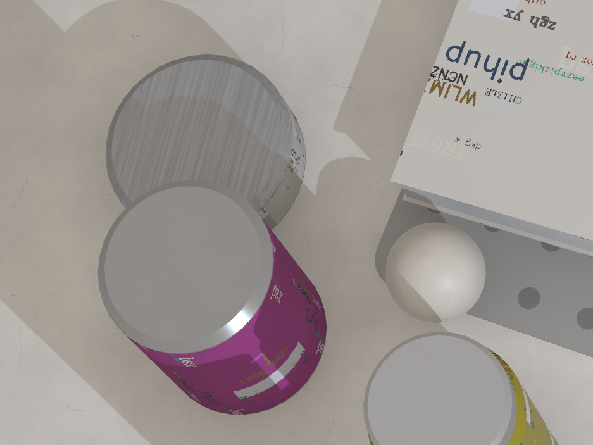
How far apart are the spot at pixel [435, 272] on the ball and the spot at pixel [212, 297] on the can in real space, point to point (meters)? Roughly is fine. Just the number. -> 0.1
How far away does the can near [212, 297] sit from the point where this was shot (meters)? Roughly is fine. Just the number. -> 1.2
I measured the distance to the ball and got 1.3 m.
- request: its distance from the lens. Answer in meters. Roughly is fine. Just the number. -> 1.3
